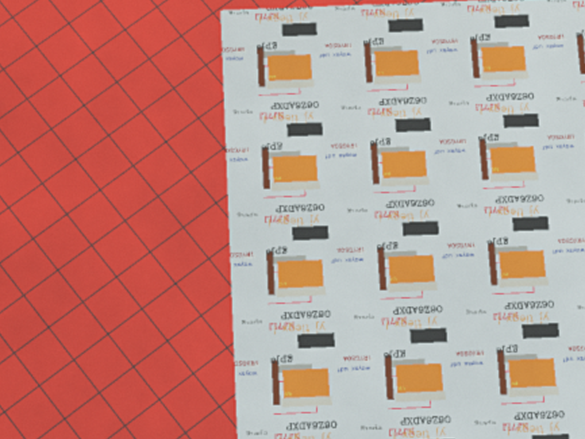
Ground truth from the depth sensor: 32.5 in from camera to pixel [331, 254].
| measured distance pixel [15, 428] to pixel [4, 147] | 4.9 in. |
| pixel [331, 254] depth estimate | 32.5 in. |
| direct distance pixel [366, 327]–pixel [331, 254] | 1.4 in. |
